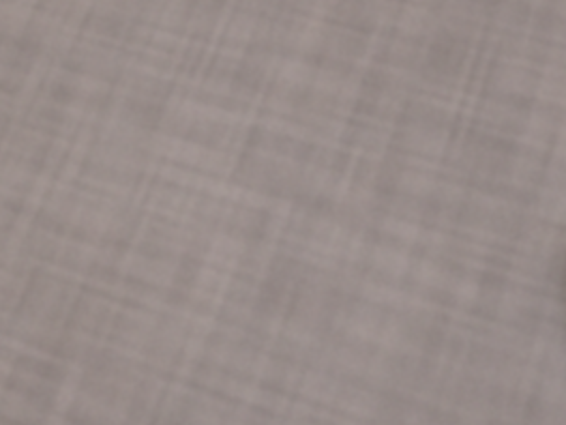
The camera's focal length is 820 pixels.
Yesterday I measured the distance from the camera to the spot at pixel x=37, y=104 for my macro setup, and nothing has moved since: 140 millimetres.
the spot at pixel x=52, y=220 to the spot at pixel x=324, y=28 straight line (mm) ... 56
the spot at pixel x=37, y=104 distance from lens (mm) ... 140
